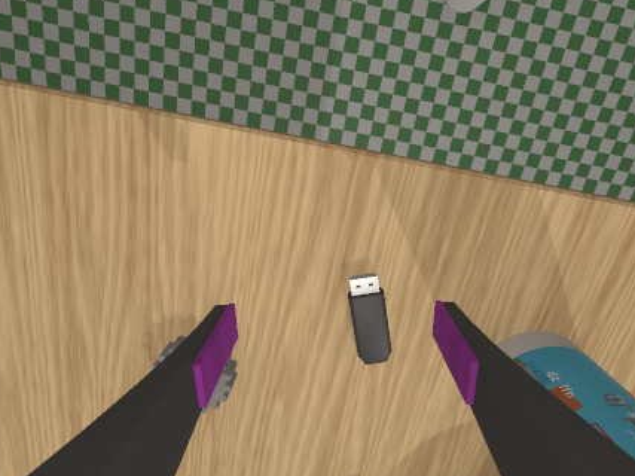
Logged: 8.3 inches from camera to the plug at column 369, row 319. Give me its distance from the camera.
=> 8.3 inches
